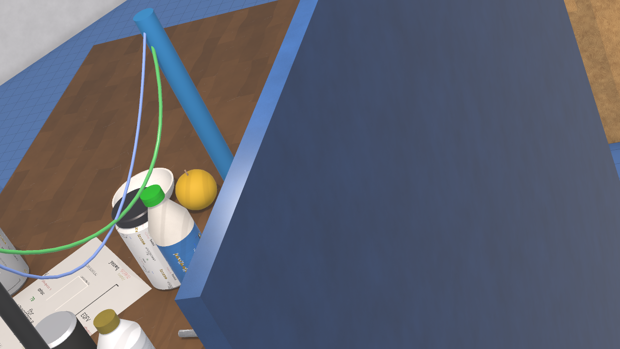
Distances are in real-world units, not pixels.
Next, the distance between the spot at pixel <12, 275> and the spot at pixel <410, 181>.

About 81.8 cm.

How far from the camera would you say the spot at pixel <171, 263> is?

Roughly 155.9 cm.

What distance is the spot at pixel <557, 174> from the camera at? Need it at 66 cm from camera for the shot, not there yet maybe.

Roughly 182 cm.

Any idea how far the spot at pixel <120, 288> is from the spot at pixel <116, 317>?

That's roughly 26.7 cm.

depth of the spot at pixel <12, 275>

177 cm.

